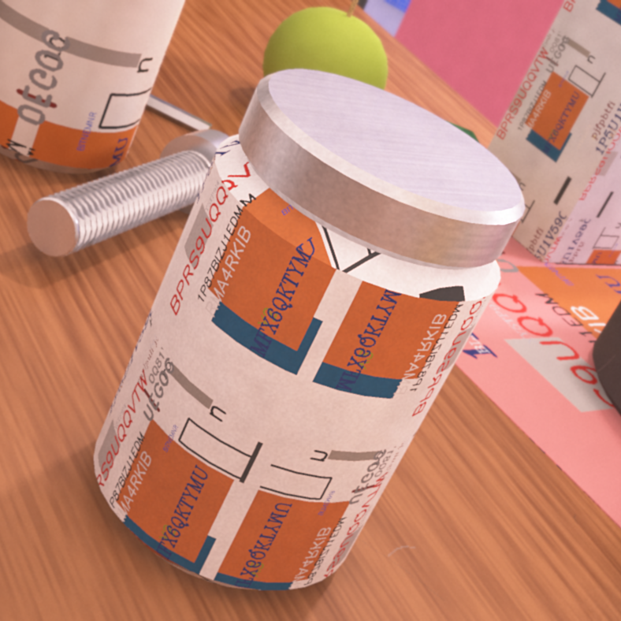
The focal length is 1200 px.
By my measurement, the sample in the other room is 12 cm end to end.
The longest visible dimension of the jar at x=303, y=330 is 13 cm.
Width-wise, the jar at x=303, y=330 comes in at 7 cm.
